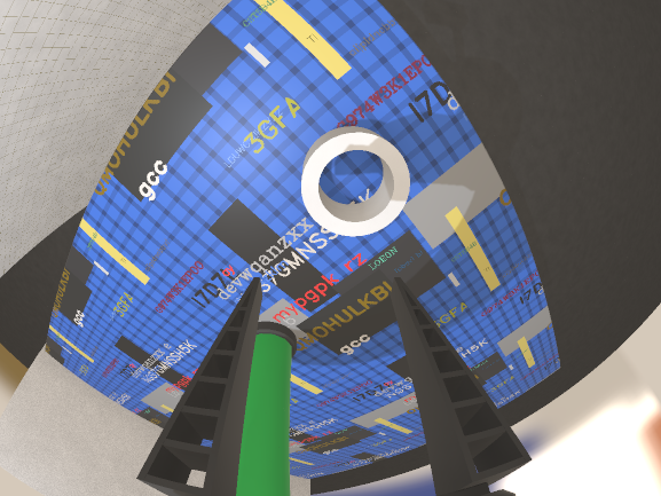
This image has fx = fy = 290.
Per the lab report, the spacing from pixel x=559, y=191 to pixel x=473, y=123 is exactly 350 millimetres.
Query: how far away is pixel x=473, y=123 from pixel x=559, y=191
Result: 350 millimetres.
